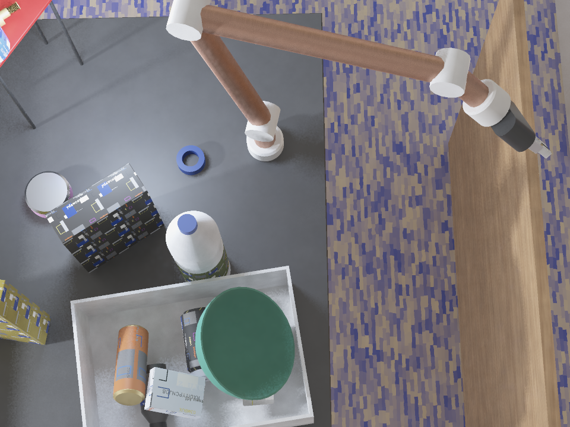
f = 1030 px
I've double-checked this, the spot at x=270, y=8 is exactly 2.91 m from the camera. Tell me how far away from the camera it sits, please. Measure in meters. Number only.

2.91

